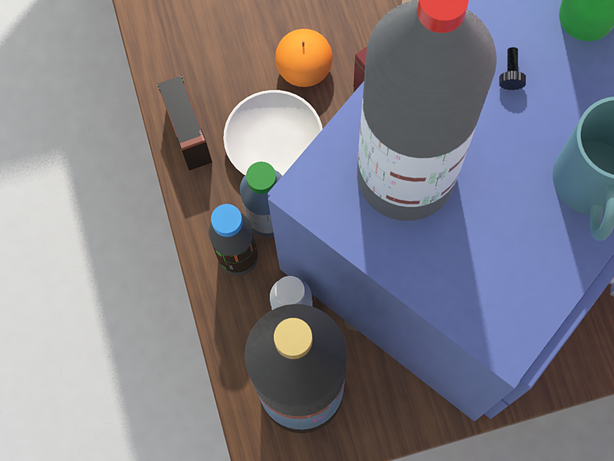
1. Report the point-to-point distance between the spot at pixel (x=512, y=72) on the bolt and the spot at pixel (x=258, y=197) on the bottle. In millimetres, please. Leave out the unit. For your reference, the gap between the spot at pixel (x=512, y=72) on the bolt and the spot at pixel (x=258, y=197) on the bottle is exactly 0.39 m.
390
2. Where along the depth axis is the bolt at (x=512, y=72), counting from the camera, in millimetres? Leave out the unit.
1243
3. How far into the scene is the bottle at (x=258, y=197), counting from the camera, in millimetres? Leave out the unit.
1427
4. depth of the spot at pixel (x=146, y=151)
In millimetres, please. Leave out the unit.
2721
